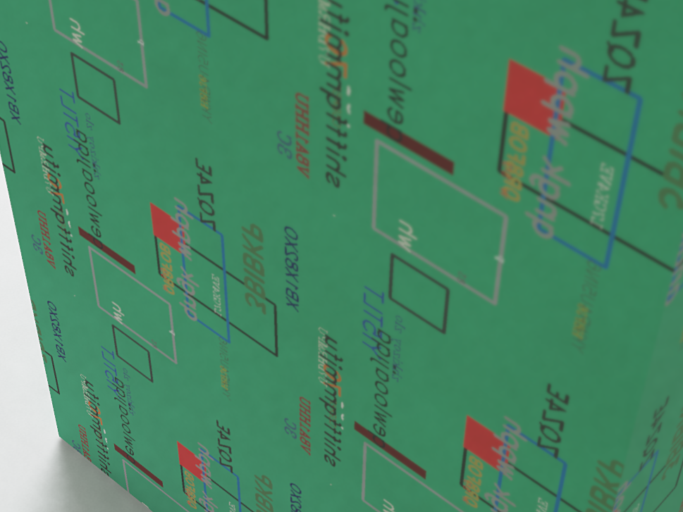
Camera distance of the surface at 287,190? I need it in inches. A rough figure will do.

approx. 12 inches

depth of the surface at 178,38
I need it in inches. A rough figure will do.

approx. 12 inches

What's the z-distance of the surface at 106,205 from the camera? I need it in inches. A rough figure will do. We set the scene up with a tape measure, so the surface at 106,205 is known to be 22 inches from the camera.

22 inches

